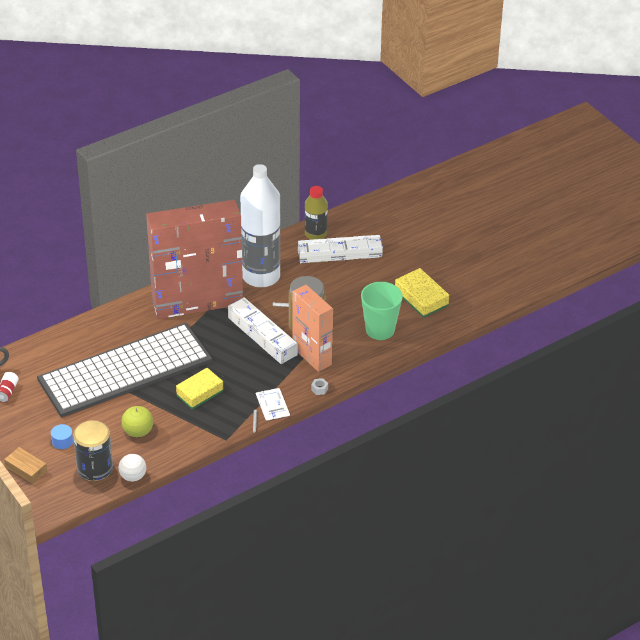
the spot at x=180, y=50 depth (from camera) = 6.67 metres.
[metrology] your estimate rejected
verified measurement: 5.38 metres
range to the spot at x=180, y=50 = 5.38 metres.
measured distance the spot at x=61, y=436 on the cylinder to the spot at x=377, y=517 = 0.55 metres.
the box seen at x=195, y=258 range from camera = 3.41 metres.
